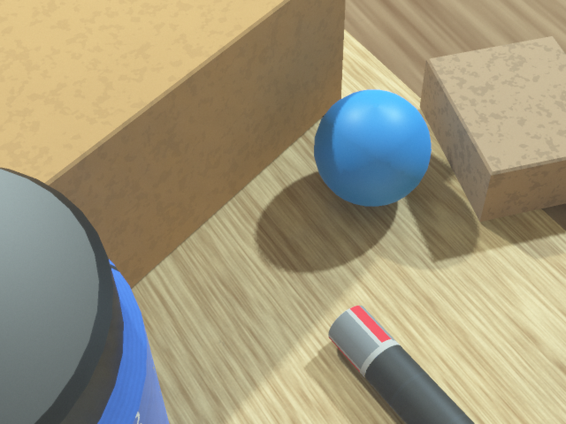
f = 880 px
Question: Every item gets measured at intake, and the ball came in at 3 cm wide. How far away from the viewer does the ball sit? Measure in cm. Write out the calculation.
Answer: Real size = 3.0 cm (given)
Opposite edges: (331, 107), (413, 188)
Size in pixels = √((413 - 331)² + (188 - 107)²) = 115 px
Depth = focal length · real size / size in pixels = 880 · 3.0 / 115 = 23.0 cm
